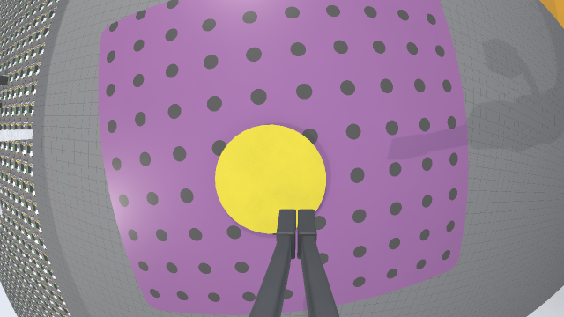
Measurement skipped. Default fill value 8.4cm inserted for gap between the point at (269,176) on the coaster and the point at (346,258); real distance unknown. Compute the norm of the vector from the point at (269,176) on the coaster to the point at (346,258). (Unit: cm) 11cm.
